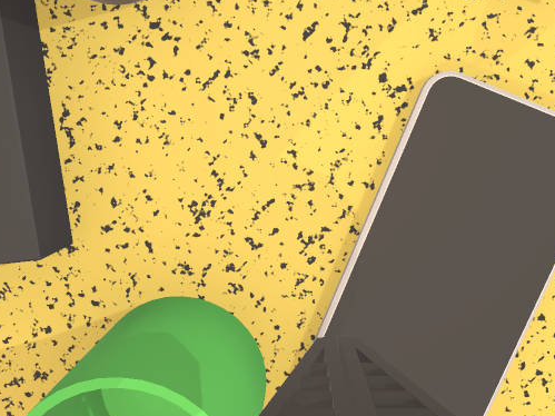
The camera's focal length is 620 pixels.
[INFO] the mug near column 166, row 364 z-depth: 18 centimeters.
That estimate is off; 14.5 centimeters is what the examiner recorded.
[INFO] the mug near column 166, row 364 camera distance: 14.5 centimeters.
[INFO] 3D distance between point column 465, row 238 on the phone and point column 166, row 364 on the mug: 9.4 centimeters.
